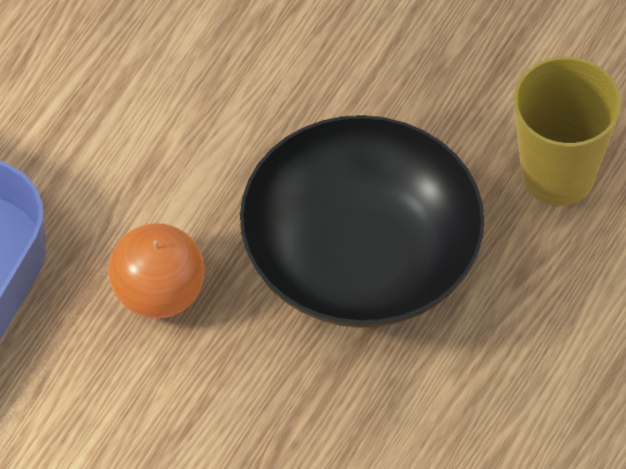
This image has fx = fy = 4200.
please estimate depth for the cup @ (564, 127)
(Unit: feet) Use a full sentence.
The camera sees the cup @ (564, 127) at a depth of 11.4 feet.
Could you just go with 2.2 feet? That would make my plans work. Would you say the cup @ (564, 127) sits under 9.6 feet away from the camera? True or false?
False
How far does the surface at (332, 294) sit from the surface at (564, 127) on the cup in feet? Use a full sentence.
Measured point to point, the surface at (564, 127) on the cup and the surface at (332, 294) are 0.8 feet apart.
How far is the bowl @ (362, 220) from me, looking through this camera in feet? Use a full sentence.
Along the camera's viewing axis, the bowl @ (362, 220) is 11.4 feet out.
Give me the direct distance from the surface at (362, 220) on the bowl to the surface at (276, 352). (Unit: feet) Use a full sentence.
The surface at (362, 220) on the bowl and the surface at (276, 352) are 0.5 feet apart.
